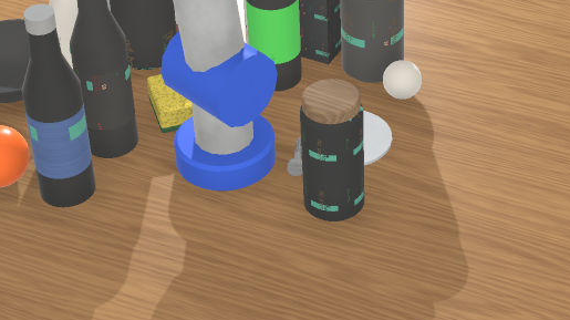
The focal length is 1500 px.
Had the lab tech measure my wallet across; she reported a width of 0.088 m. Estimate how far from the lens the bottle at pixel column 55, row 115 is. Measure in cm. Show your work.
Actual span: about 5.8 cm
Opposite edges: (26, 110), (82, 100)
Apparent span = sqrt((82 - 26)^2 + (110 - 100)^2) = 57 px
Distance = focal length * actual span / apparent span = 1500 * 5.8 / 57 = 152.6 cm
